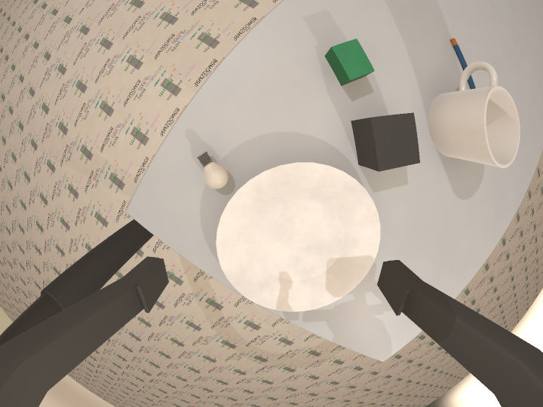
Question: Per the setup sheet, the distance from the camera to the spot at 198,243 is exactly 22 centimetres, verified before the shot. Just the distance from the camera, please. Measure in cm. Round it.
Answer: 22

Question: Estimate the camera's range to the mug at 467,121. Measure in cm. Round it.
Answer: 13

